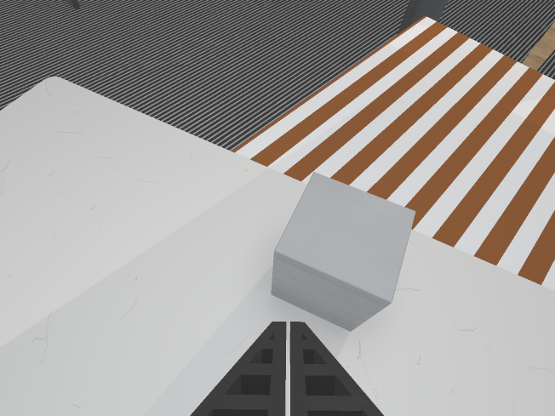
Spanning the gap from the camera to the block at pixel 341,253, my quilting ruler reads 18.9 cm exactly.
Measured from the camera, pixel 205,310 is 26.6 cm away.
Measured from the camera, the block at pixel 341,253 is 18.9 cm away.
